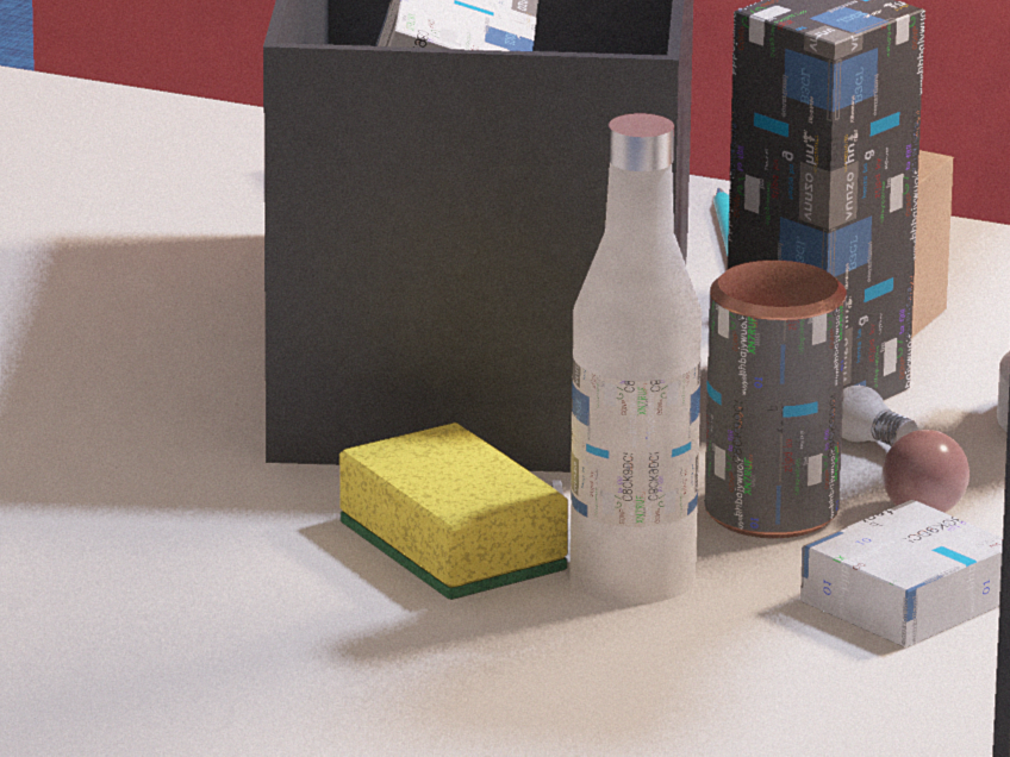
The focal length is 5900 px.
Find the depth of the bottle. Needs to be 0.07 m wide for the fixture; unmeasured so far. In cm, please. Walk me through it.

Physical size ≈ 5.9 cm
Opposite edges: (572, 357), (700, 360)
Apparent size = √((700 - 572)² + (360 - 357)²) = 128 px
Distance = focal length × physical size / apparent size = 5900 × 5.9 / 128 = 272.0 cm
